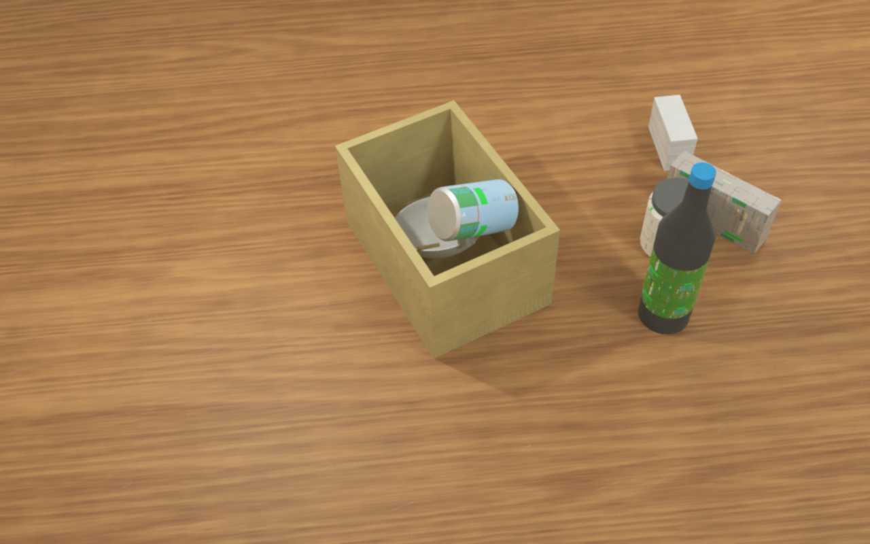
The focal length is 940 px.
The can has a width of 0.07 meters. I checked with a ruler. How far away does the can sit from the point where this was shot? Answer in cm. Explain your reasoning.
Real size = 7.0 cm (your figure)
Opposite edges: (469, 184), (476, 236)
Size in pixels = sqrt((476 - 469)^2 + (236 - 184)^2) = 52 px
Distance = focal length * real size / size in pixels = 940 * 7.0 / 52 = 126.5 cm
